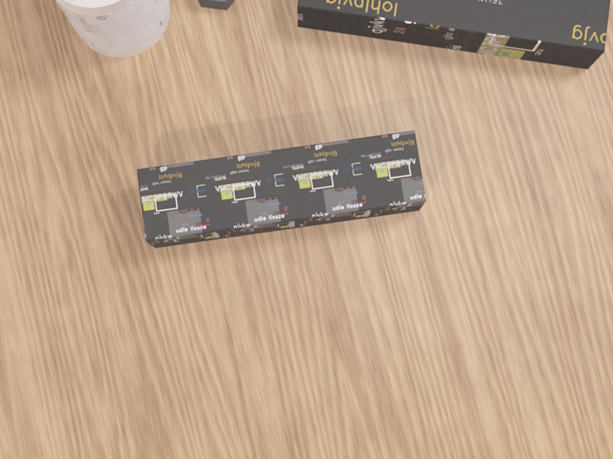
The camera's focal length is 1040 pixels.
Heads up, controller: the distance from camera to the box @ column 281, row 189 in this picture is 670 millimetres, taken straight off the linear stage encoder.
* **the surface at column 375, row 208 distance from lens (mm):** 672
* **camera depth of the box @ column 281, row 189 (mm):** 670
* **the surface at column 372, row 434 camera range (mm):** 691
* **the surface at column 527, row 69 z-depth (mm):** 726
